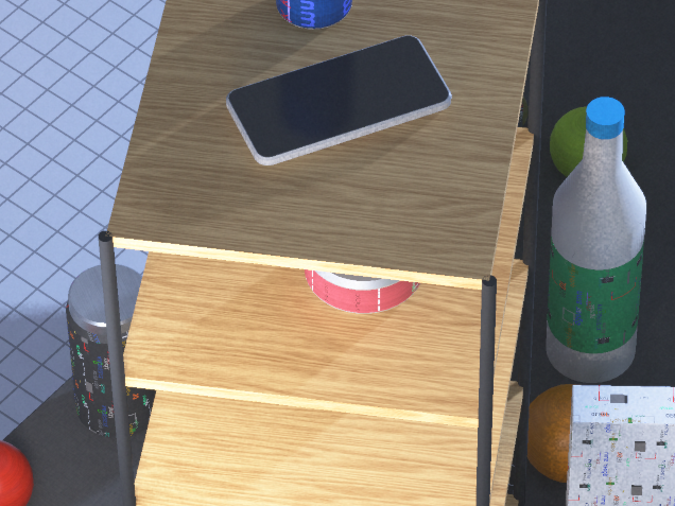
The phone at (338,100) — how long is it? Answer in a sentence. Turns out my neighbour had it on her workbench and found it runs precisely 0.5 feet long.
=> No need to estimate: it's 0.5 feet.
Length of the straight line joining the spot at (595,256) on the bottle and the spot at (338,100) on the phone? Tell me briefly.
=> 1.9 feet
